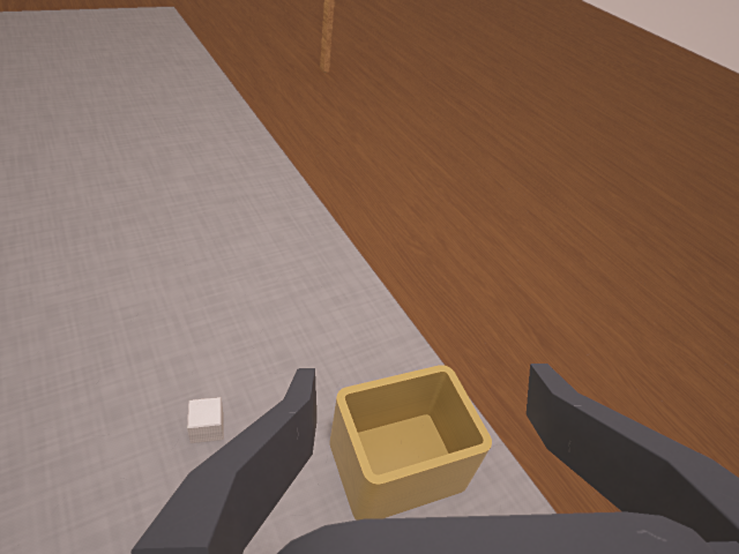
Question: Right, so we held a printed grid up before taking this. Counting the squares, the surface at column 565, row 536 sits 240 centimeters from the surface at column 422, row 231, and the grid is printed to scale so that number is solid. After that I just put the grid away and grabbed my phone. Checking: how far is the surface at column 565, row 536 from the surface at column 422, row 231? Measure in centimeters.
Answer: 240

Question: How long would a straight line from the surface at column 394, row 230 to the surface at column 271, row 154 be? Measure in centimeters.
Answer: 153.6

